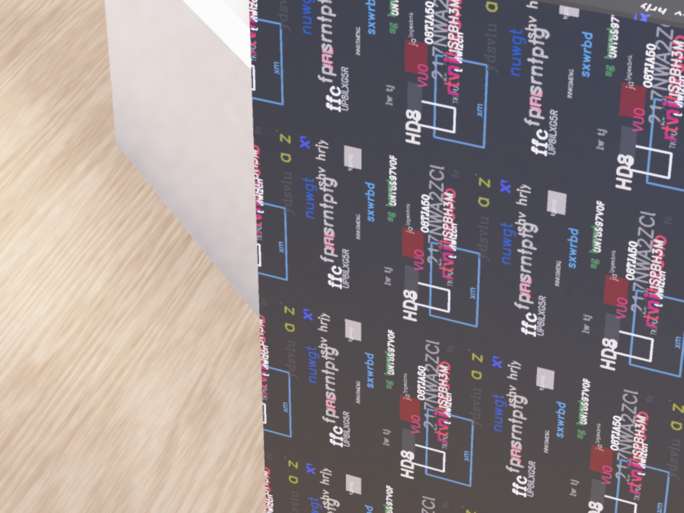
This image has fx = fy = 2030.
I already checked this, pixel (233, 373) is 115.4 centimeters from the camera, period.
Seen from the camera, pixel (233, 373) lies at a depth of 115.4 centimeters.
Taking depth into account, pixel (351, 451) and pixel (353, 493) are 2 centimeters apart.
